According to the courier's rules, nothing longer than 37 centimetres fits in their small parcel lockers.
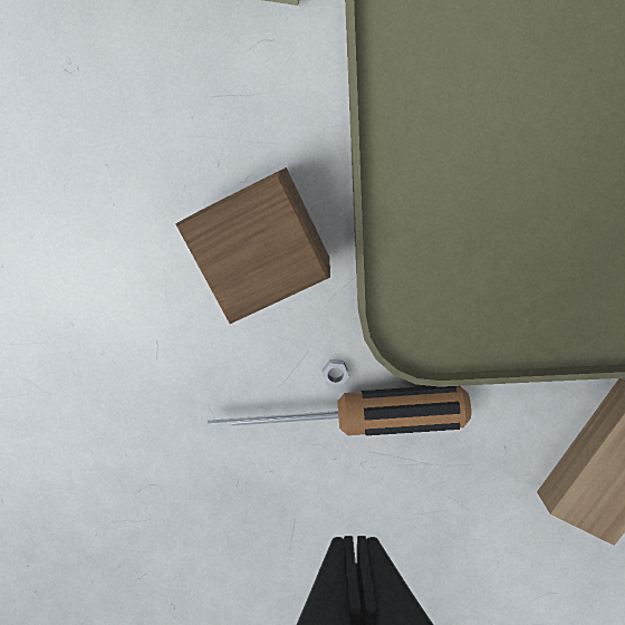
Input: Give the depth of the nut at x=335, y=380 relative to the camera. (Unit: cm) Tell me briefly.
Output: The nut at x=335, y=380 sits 24.3 centimetres from the camera.
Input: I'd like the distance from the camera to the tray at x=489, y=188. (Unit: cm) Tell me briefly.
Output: The tray at x=489, y=188 sits 22 centimetres from the camera.
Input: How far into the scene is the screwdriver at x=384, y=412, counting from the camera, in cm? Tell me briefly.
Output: Measured from the camera, the screwdriver at x=384, y=412 is 23 centimetres away.
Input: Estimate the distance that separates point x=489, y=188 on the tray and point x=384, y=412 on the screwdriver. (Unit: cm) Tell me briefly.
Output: The distance from point x=489, y=188 on the tray to point x=384, y=412 on the screwdriver is 9.3 centimetres.
